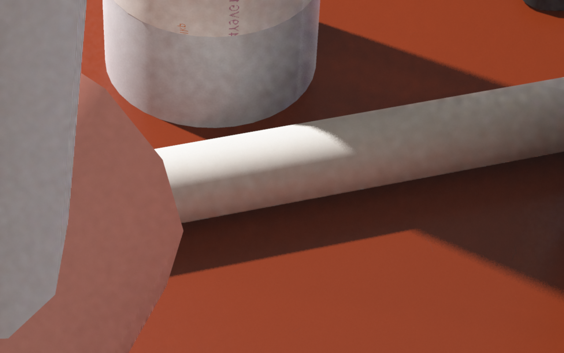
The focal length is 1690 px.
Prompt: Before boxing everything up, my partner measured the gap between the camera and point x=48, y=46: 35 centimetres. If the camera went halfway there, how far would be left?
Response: 17.5 centimetres

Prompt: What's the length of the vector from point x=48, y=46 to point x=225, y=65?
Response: 41.8 centimetres

